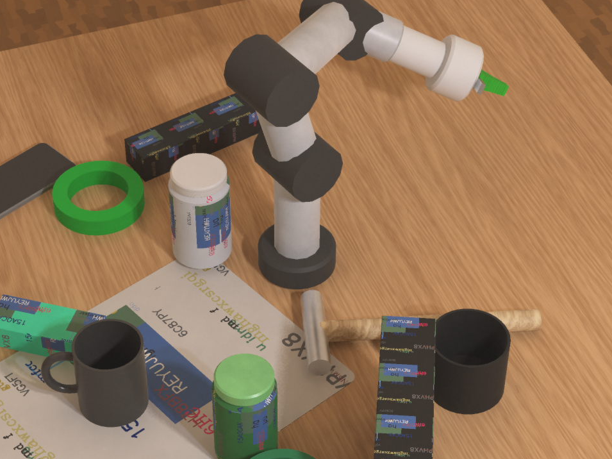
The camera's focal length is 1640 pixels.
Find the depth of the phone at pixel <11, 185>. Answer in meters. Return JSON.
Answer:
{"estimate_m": 2.07}
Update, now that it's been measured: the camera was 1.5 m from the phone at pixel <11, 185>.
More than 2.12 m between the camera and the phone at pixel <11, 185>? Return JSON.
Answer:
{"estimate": false}
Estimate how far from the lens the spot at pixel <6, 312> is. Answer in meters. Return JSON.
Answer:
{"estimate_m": 1.36}
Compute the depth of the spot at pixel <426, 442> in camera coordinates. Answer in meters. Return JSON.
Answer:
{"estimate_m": 1.14}
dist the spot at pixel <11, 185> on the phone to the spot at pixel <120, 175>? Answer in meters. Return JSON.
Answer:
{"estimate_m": 0.1}
